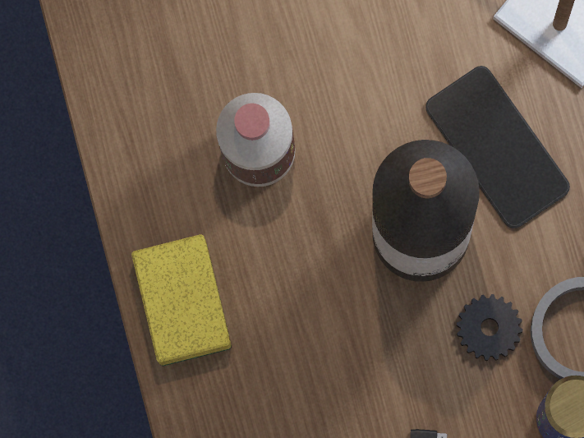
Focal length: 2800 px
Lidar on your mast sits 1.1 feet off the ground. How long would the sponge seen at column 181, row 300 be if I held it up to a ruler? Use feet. 0.3 feet
